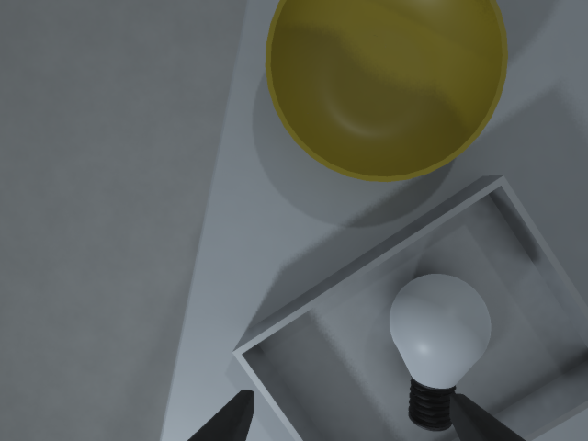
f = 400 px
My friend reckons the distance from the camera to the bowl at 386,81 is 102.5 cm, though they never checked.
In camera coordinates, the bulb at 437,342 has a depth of 20.1 cm.
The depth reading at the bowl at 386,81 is 24.2 cm.
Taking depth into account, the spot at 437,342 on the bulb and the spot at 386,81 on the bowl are 15.3 cm apart.
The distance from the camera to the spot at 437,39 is 23.4 cm.
